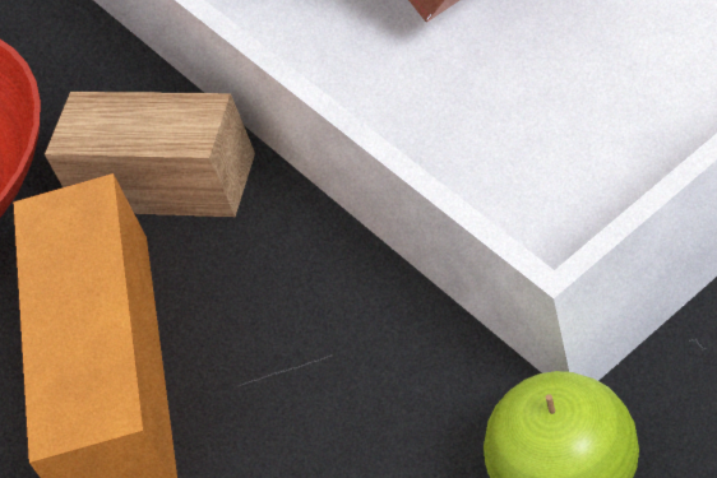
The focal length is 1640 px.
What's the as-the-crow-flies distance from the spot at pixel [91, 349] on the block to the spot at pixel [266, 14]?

24.8 cm.

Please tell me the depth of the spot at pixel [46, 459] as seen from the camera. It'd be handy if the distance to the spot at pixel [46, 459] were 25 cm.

67.1 cm.

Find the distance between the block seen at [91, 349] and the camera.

69.9 cm.

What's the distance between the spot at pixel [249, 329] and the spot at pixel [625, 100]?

21 cm.

